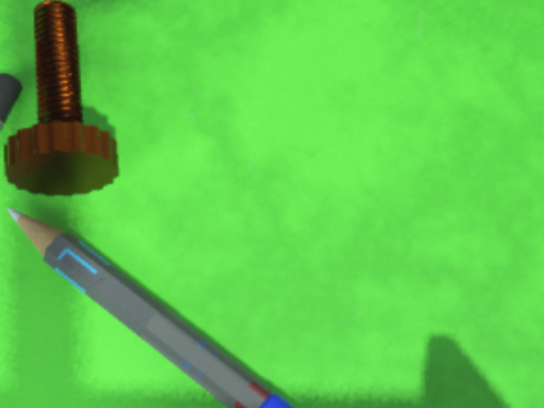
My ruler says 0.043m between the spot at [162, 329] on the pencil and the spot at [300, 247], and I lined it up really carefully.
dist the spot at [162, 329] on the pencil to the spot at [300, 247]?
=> 0.043m
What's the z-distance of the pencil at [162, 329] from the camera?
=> 0.186m
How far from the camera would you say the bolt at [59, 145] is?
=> 0.183m
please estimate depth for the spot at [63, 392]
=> 0.189m
